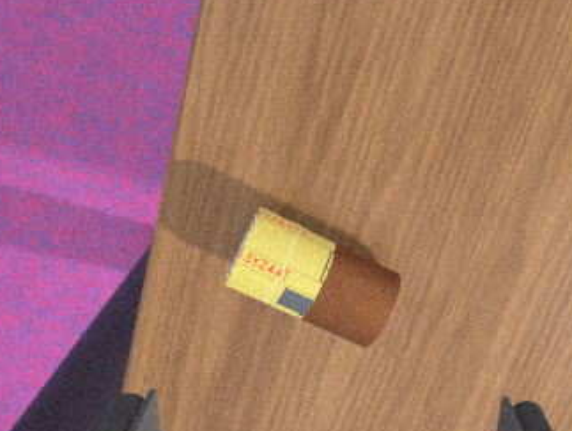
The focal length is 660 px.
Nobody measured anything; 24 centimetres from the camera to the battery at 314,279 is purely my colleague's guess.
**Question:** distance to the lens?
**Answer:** 24.1 centimetres

